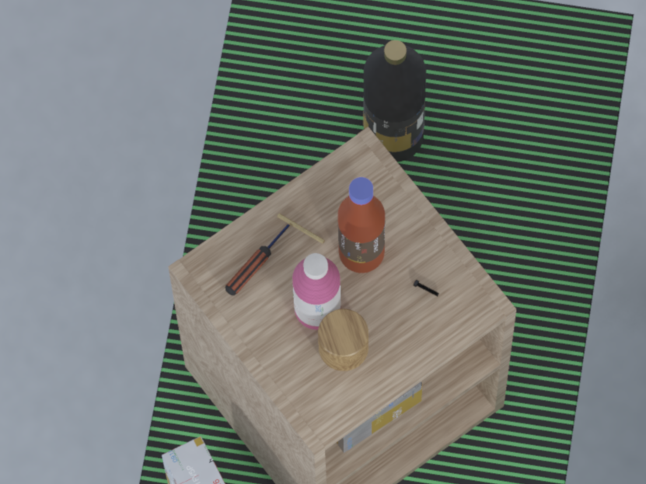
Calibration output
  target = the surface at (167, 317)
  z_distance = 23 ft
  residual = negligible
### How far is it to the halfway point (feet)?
11.5

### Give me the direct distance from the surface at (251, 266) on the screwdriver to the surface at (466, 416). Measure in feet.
2.1

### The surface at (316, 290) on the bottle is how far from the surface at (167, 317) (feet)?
6.4

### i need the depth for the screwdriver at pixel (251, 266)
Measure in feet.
17.2

